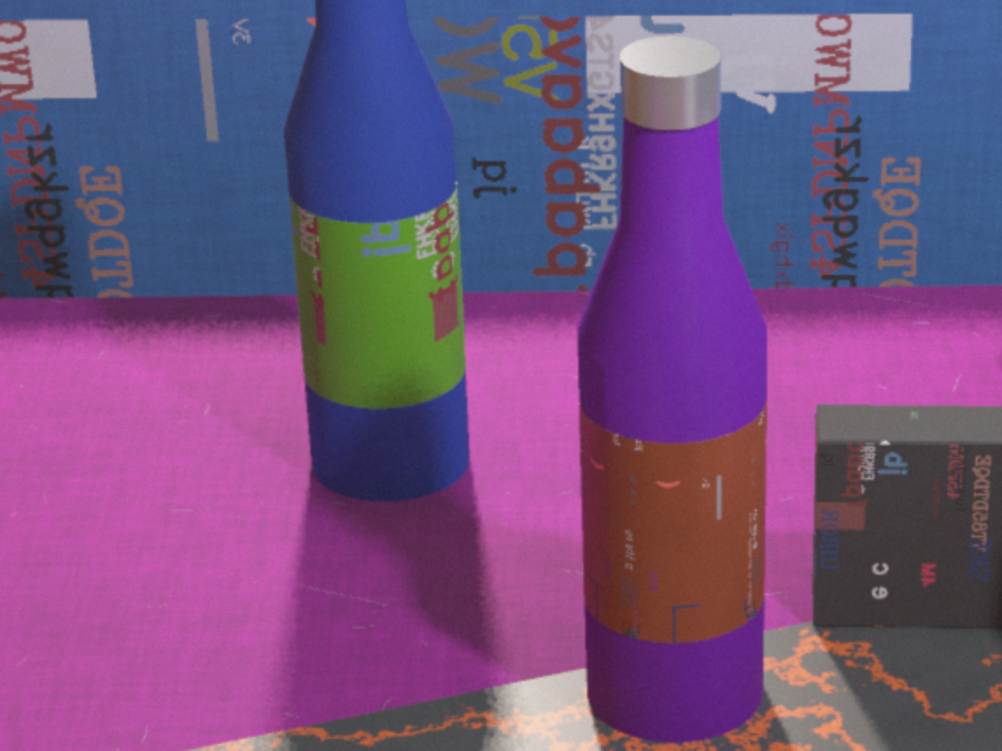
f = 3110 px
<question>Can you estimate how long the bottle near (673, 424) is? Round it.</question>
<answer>23 cm</answer>
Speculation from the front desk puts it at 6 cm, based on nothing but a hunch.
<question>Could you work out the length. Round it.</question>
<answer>23 cm</answer>
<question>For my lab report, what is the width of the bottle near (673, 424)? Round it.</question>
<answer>6 cm</answer>
